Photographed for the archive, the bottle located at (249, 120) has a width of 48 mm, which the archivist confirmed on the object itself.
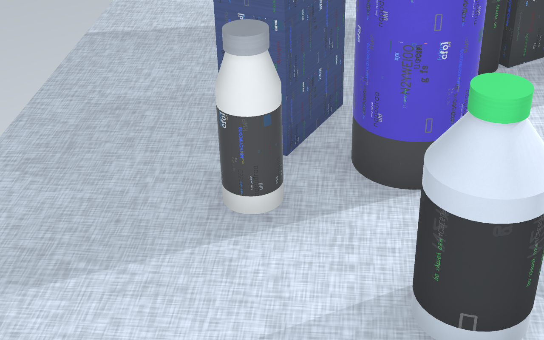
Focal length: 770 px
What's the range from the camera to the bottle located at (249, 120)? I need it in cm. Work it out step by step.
Actual span ≈ 4.8 cm (from the question)
Edges: (217, 117), (281, 115)
Span in the image = √((281 − 217)² + (117 − 115)²) = 64 px
Distance = focal length × actual span / span in the image = 770 × 4.8 / 64 = 57.8 cm
